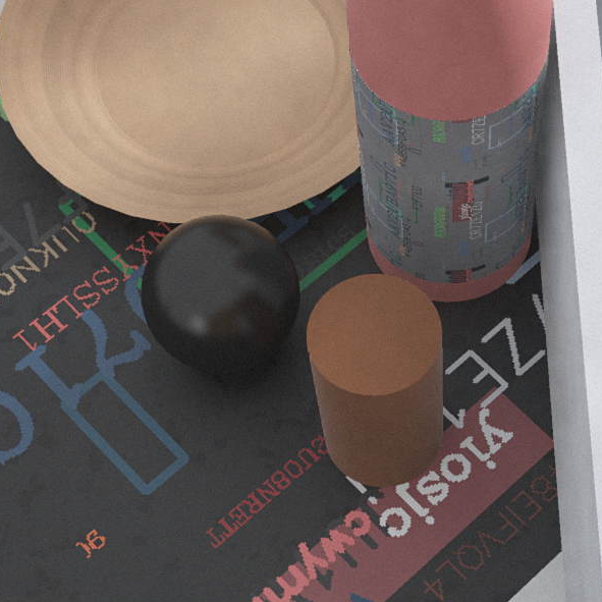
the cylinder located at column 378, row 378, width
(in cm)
4.2 cm.
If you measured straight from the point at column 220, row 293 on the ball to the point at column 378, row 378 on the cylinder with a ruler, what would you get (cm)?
7.7 cm.
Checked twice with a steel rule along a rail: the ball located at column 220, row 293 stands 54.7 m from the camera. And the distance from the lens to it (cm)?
It looks closer to 54.7 cm, so I'd double-check that 54.7 m.
